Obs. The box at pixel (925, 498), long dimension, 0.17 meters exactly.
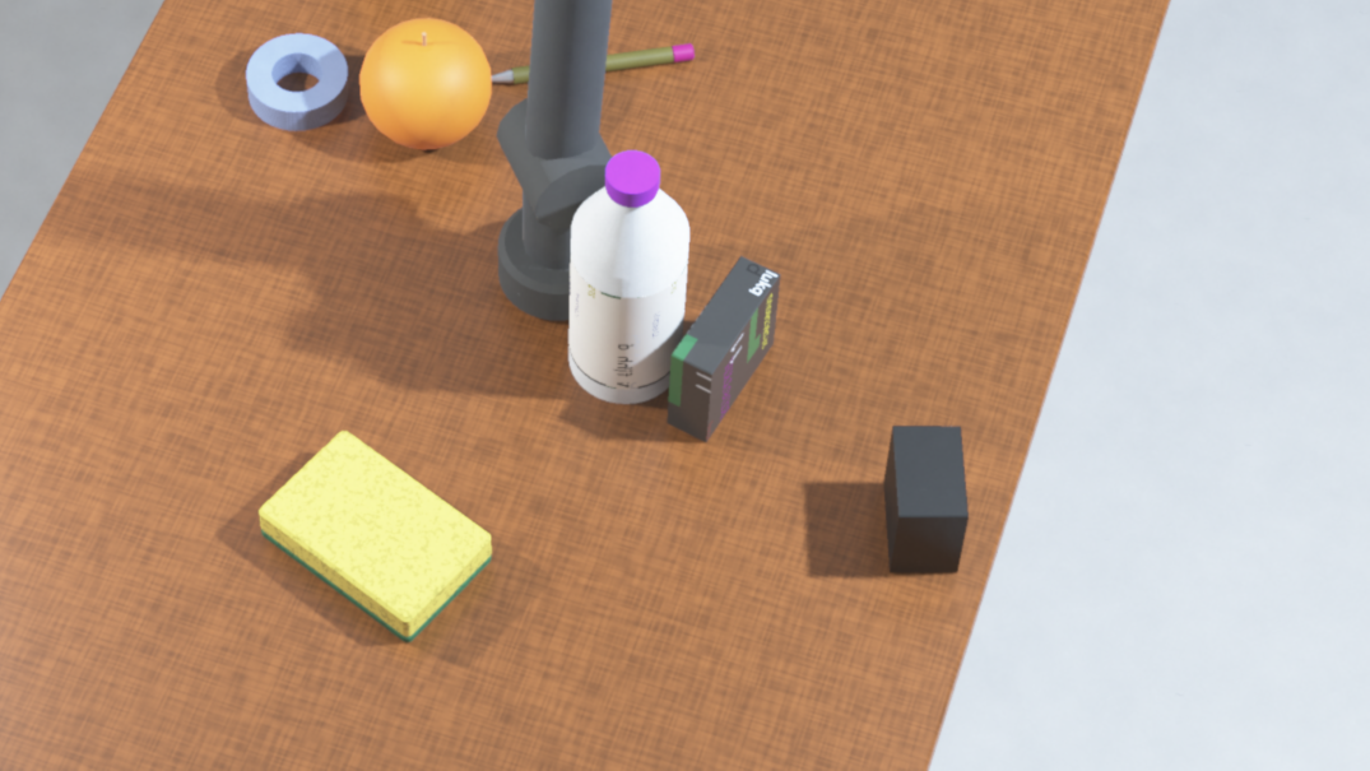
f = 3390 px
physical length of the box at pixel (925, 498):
0.17 meters
